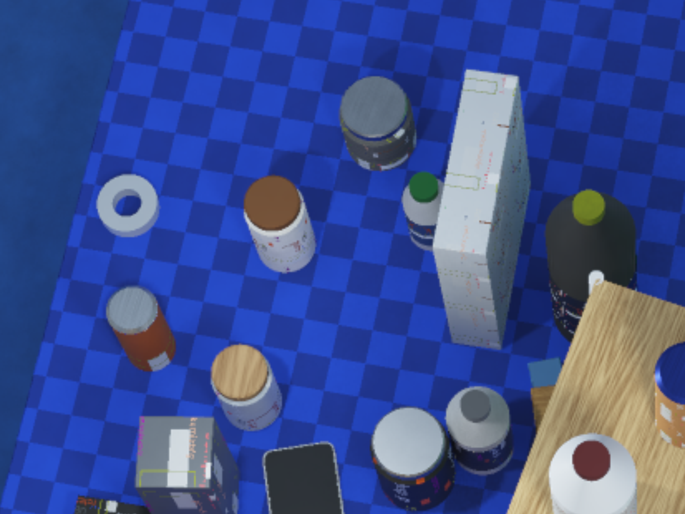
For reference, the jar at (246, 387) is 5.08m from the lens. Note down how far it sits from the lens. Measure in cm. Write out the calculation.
Depth = 508.0 cm, as given
So the depth is 508.0 cm.
